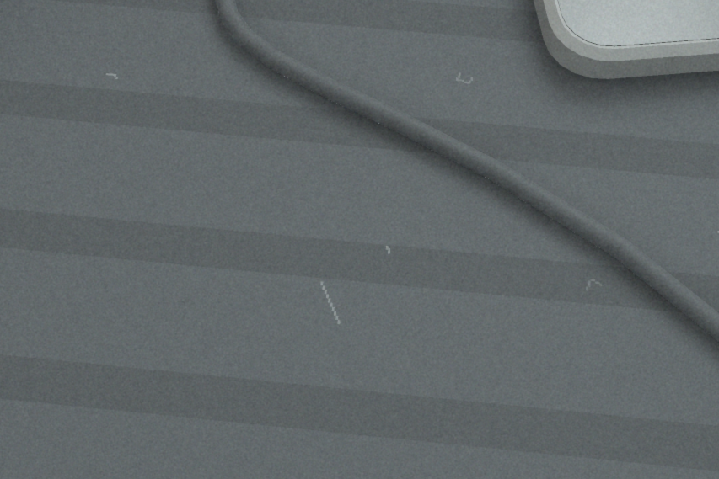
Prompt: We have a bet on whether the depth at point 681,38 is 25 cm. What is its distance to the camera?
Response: Approximately 22 cm.

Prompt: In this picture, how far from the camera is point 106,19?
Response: Approximately 23 cm.

